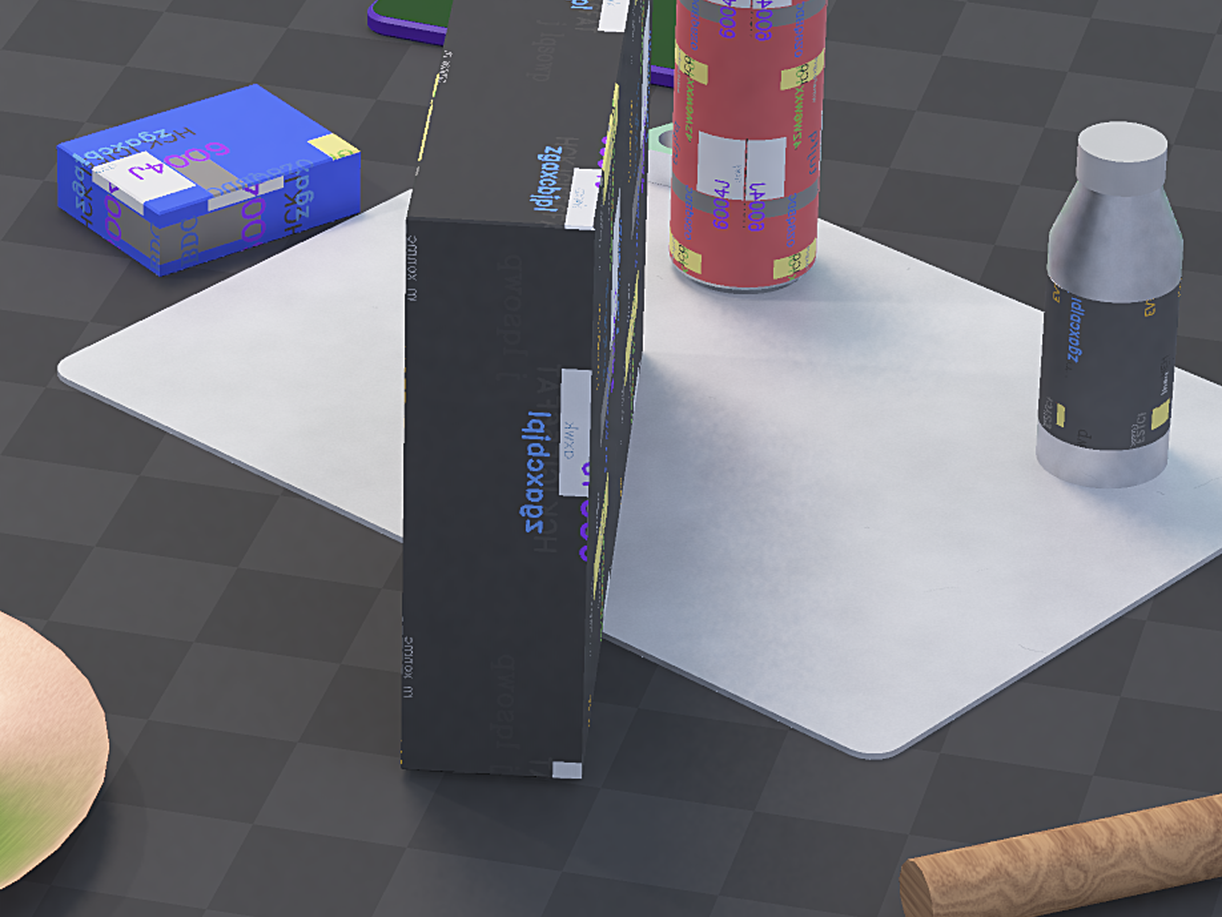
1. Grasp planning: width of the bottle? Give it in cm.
4 cm
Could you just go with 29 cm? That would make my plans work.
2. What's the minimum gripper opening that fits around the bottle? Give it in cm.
4 cm
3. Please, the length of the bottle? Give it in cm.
13 cm
